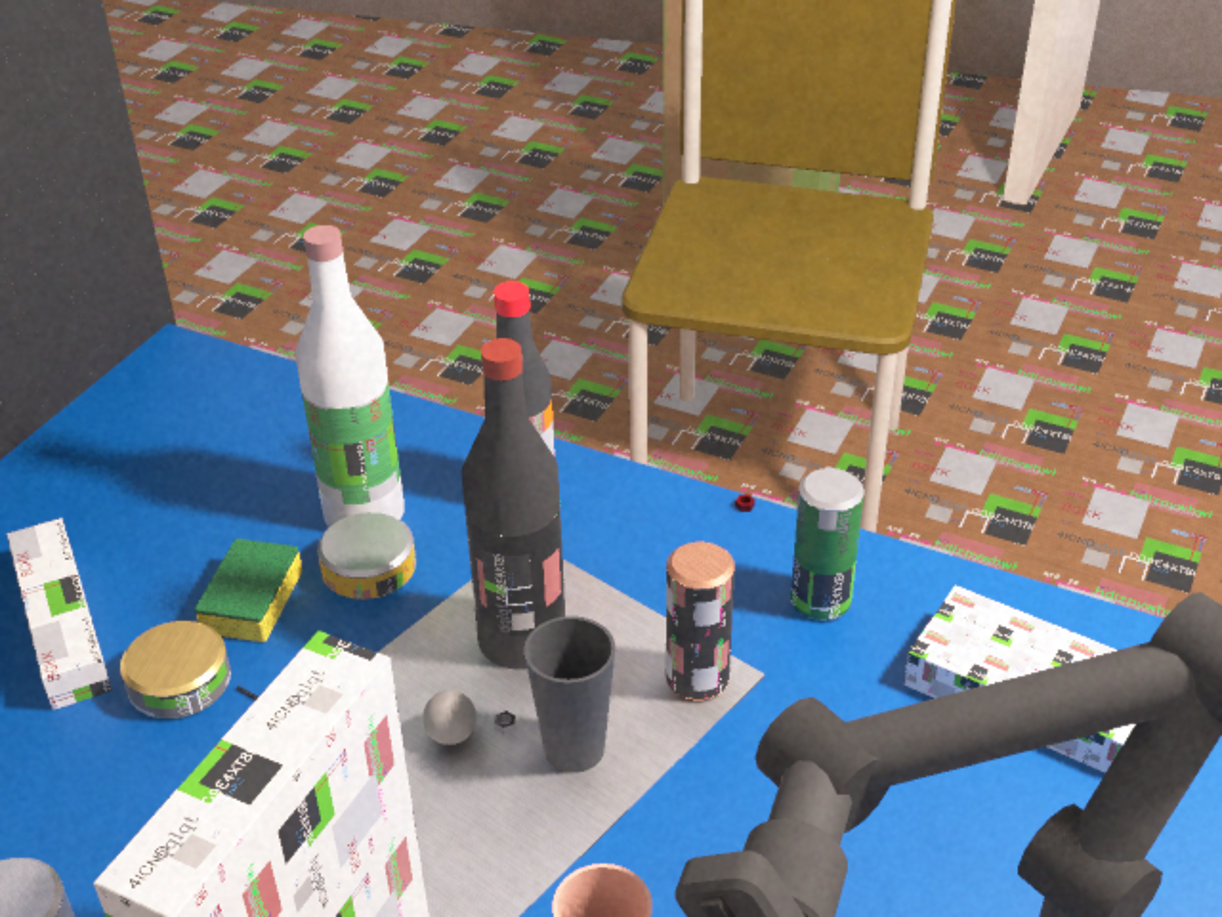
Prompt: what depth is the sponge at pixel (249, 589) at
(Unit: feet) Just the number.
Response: 4.5

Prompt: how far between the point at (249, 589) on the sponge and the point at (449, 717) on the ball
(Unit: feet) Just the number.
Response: 0.8

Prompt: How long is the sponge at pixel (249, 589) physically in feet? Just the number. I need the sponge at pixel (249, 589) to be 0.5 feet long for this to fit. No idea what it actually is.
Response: 0.3

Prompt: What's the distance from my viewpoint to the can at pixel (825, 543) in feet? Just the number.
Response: 4.3

